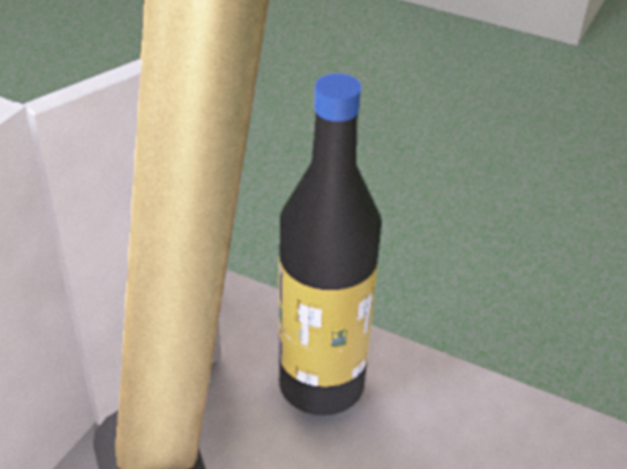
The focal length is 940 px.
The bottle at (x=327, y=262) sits 67.3 cm from the camera.
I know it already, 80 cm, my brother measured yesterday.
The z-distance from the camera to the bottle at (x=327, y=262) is 80 cm.
